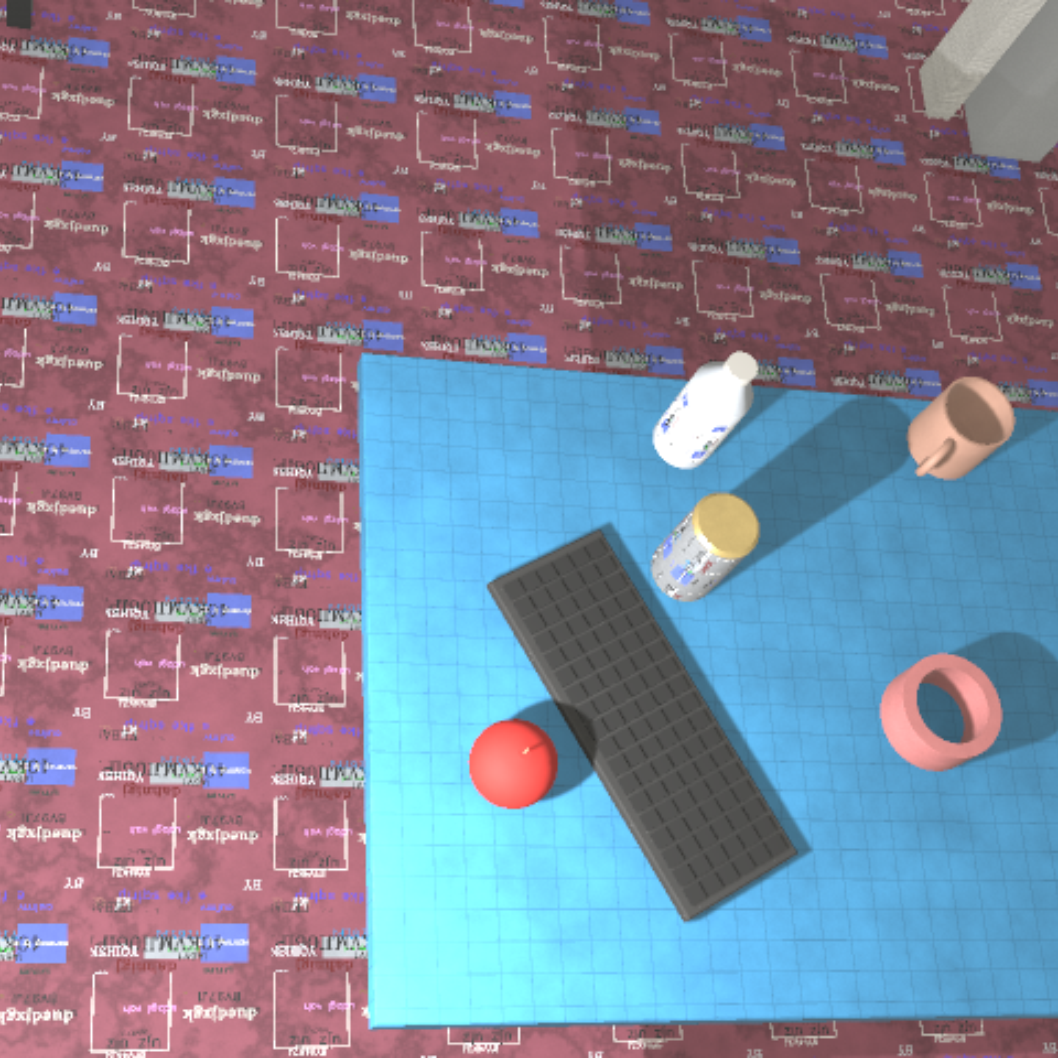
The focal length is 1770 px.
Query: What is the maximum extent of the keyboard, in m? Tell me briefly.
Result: Around 0.35m, longest side.
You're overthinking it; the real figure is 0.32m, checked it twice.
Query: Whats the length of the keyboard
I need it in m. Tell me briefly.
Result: 0.32m, going by the figure you gave.
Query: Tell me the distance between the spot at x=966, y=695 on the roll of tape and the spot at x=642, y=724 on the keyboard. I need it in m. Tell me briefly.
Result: It comes to 0.31m.
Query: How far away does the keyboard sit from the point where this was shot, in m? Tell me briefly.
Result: 1.48m from the camera.
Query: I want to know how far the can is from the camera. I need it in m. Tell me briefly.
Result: The camera is 1.46m from the can.
